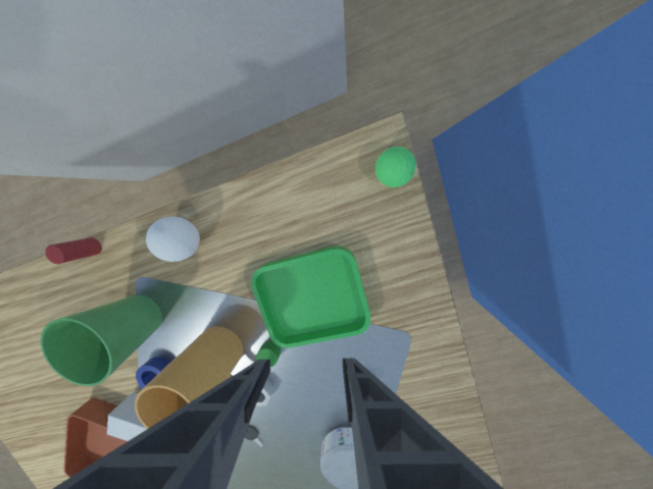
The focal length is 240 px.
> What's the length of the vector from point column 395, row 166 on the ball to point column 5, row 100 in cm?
64.1 centimetres
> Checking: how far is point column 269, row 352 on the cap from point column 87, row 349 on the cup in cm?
23.9 centimetres
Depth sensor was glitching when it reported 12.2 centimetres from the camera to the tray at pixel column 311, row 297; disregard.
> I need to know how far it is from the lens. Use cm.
32.2 centimetres
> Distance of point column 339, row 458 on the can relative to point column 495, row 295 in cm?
67.1 centimetres
